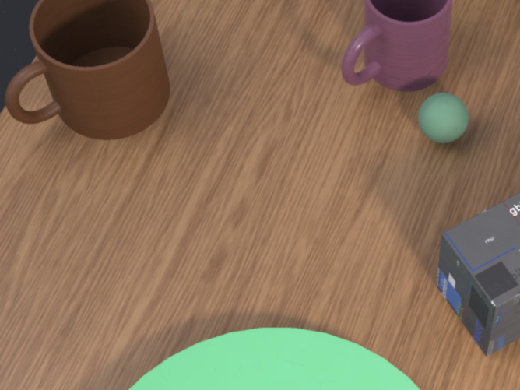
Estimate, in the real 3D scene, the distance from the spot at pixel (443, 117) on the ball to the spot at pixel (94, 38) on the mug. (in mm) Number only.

289

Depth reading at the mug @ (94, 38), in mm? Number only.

1016

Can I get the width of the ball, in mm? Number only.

37

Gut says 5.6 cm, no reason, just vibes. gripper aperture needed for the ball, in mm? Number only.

37

